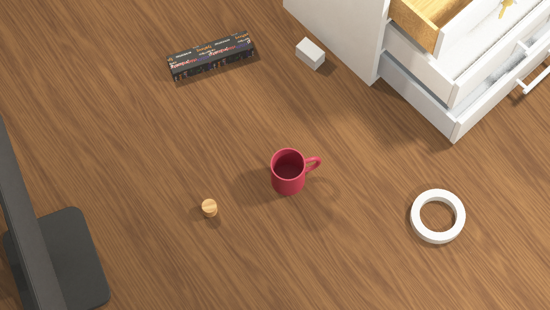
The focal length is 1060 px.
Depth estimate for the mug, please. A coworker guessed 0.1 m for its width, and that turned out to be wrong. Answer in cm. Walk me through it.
Physical size ≈ 8.0 cm
Endpoints: (273, 155), (304, 179)
Size in the image = √((304 - 273)² + (179 - 155)²) = 39 px
Distance = focal length × physical size / size in the image = 1060 × 8.0 / 39 = 217.4 cm
